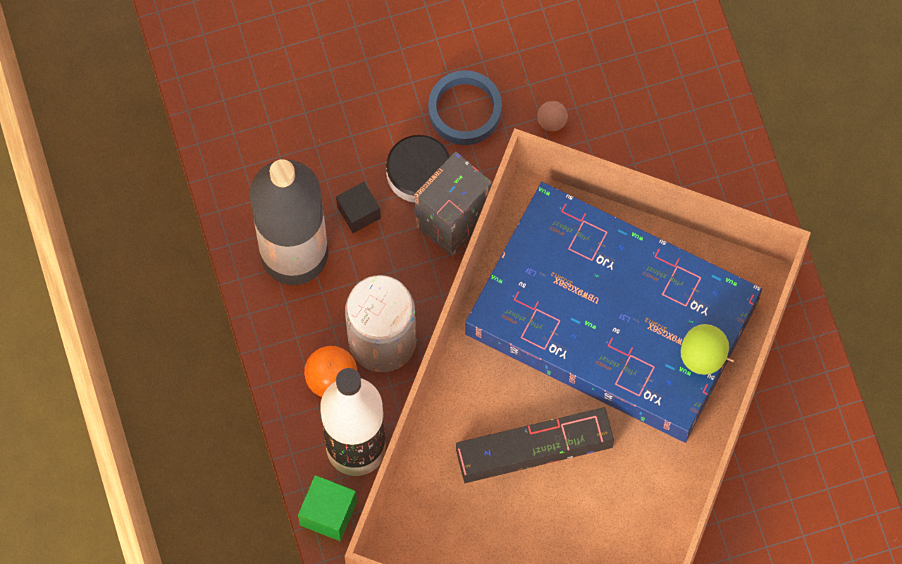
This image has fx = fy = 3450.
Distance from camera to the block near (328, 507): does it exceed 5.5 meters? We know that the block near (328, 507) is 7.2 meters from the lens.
yes

